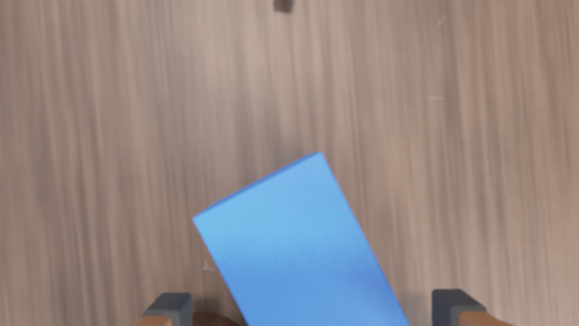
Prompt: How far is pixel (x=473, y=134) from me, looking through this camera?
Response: ~16.2 cm.

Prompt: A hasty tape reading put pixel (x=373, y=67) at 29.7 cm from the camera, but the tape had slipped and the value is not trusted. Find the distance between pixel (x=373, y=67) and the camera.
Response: ~16 cm.

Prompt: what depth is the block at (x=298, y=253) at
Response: ~11.6 cm.

